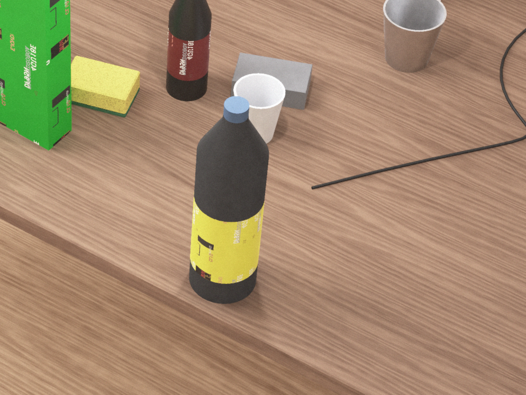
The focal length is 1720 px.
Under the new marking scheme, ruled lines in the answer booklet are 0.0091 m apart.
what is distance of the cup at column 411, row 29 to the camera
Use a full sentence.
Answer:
The z-distance from the camera to the cup at column 411, row 29 is 2.56 m.
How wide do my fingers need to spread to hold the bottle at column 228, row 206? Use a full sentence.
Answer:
For the bottle at column 228, row 206, the width is 0.09 m.
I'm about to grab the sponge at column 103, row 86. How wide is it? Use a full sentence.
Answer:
The sponge at column 103, row 86 measures 0.1 m across.
